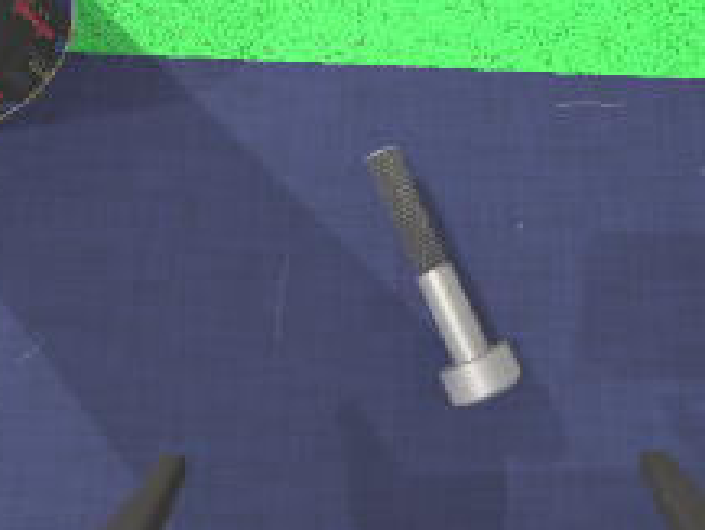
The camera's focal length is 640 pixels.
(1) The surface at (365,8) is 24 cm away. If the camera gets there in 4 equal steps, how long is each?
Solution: 6 cm
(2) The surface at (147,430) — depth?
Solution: 22.3 cm
